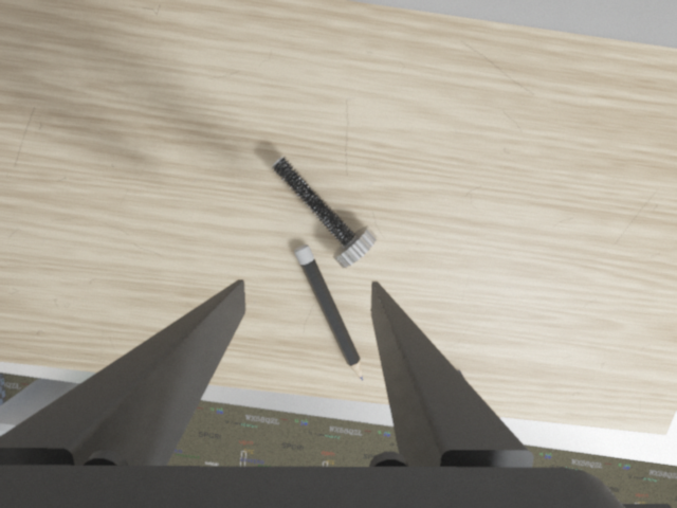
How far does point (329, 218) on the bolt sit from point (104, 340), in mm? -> 182
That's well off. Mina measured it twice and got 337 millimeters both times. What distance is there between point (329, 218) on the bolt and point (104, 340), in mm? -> 337
